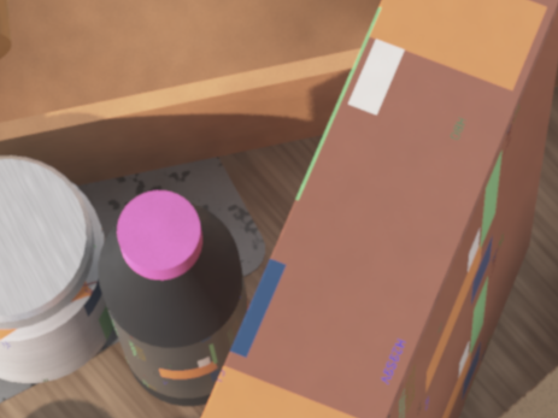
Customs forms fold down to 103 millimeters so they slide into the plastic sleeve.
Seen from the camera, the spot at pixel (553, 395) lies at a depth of 1113 millimeters.
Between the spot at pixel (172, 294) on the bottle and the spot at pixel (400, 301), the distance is 190 millimeters.
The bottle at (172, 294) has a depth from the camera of 1062 millimeters.
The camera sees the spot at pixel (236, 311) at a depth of 1105 millimeters.
